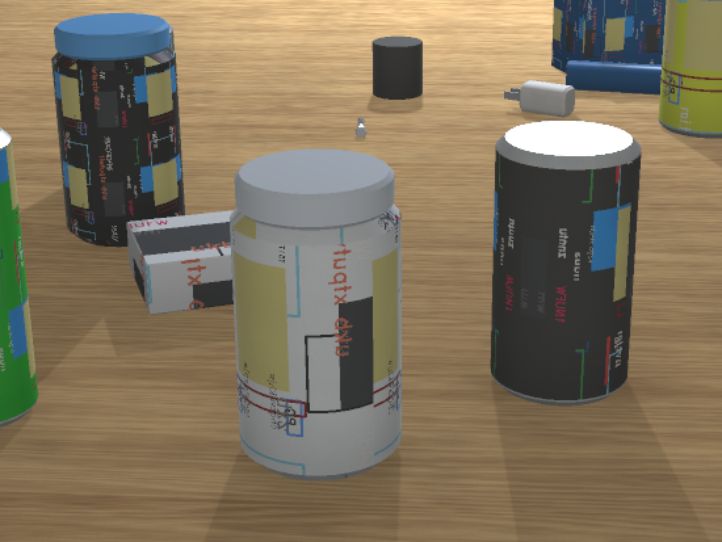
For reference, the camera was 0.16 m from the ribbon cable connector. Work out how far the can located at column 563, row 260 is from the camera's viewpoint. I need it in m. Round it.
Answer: about 0.63 m
